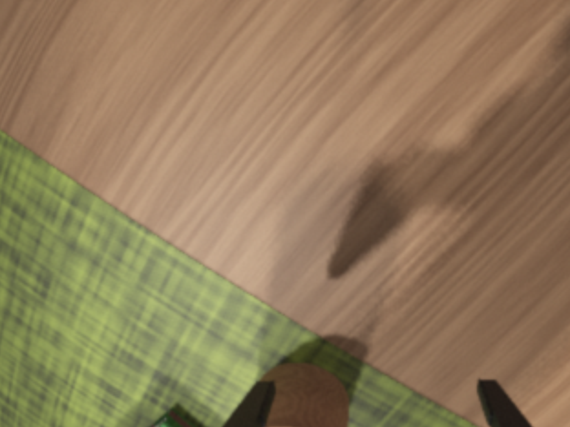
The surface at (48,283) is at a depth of 24.6cm.
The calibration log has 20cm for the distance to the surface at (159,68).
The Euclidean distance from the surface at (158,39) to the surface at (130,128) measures 4.1cm.
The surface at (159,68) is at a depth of 20cm.
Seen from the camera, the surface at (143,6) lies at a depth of 19.4cm.
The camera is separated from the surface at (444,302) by 20.5cm.
